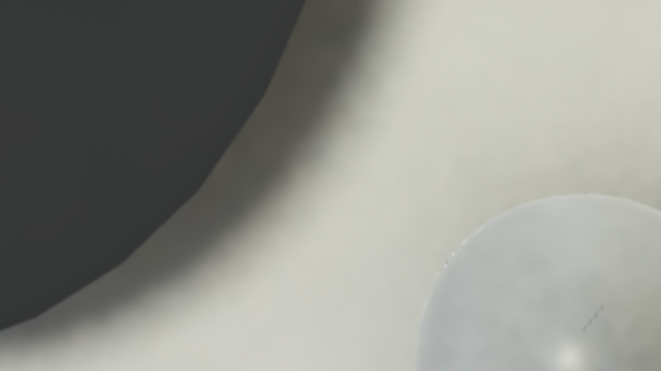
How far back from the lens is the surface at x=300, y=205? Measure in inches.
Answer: 5.7 inches
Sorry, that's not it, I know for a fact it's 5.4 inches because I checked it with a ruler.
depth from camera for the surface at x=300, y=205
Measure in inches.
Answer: 5.4 inches
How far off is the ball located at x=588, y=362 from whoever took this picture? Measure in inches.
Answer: 3.8 inches
